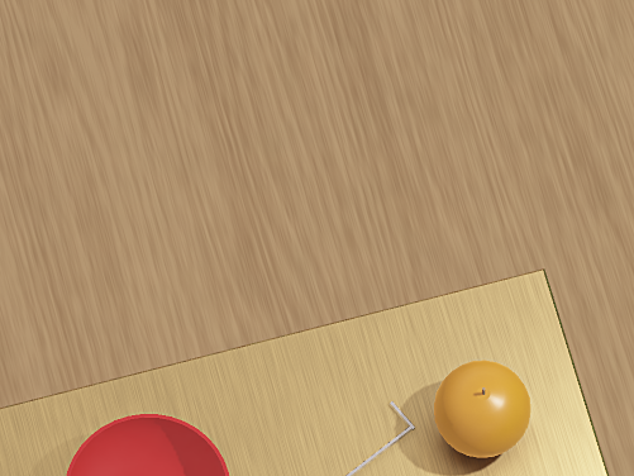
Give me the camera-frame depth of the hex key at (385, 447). 14 feet
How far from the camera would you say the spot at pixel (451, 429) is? 13.8 feet
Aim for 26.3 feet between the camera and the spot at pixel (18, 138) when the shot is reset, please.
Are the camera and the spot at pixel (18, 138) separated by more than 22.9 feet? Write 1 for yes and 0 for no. 0
